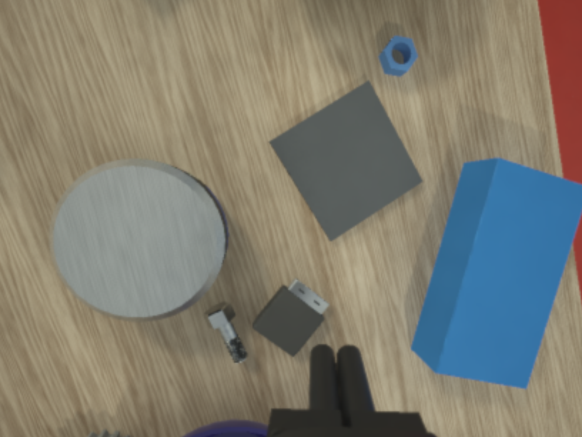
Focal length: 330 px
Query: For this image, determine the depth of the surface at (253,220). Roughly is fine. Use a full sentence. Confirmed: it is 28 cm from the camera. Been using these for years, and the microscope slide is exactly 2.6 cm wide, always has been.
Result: The surface at (253,220) sits 28 cm from the camera.
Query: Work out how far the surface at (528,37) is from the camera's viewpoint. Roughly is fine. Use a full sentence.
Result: Seen from the camera, the surface at (528,37) lies at a depth of 30 cm.
